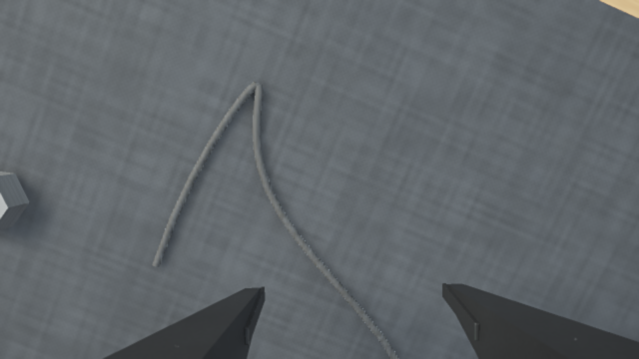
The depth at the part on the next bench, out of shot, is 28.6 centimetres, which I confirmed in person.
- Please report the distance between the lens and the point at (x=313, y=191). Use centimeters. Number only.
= 18.9
